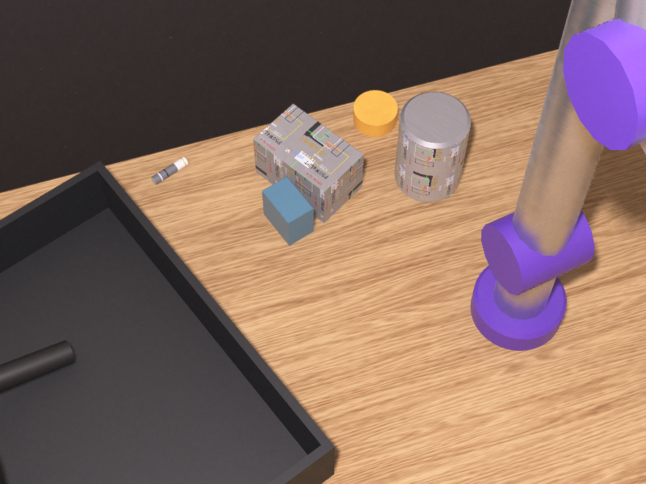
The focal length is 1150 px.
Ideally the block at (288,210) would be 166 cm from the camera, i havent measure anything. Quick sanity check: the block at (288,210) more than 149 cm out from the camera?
No

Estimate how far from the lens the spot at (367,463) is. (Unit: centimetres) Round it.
Approximately 112 cm

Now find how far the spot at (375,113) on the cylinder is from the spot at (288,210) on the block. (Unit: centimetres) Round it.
Approximately 18 cm

